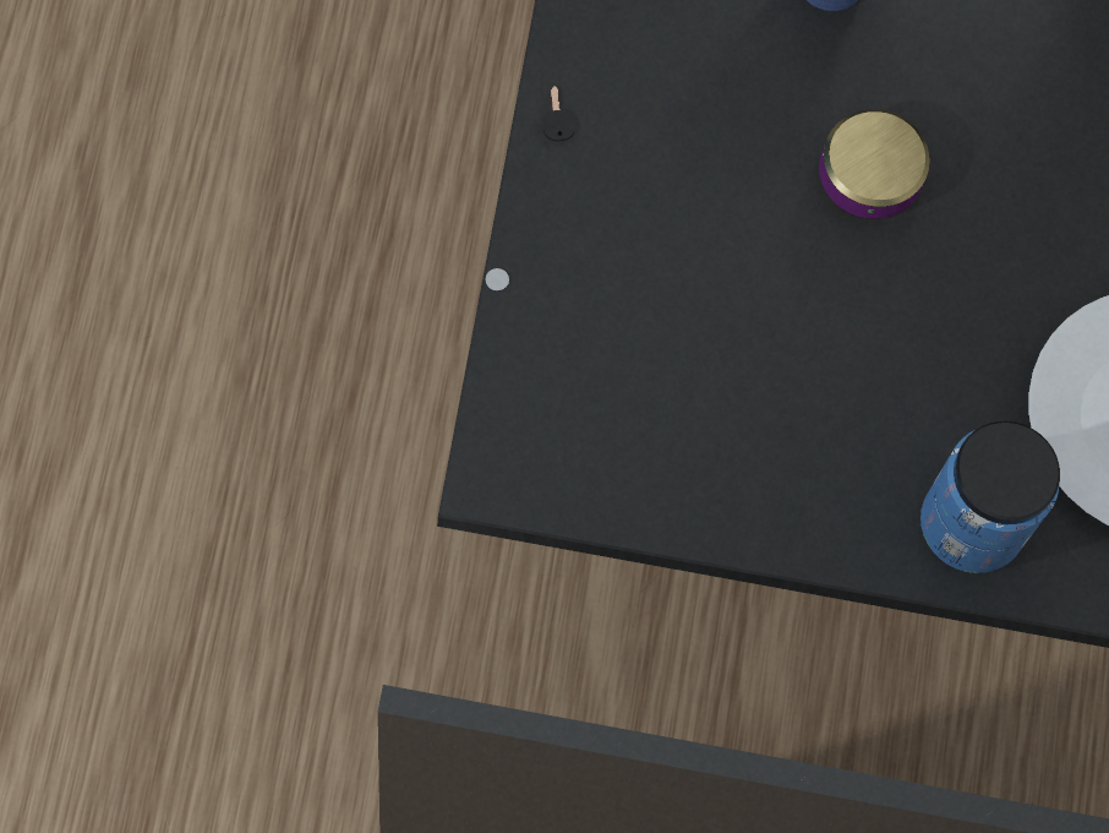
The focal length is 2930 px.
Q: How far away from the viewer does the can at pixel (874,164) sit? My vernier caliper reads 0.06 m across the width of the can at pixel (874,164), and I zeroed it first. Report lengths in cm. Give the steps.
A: Physical size ≈ 6.0 cm (as stated)
Edge pixels: (824, 147), (925, 181)
Size in pixels = √((925 − 824)² + (181 − 147)²) = 107 px
Distance = focal length × physical size / size in pixels = 2930 × 6.0 / 107 = 164.3 cm
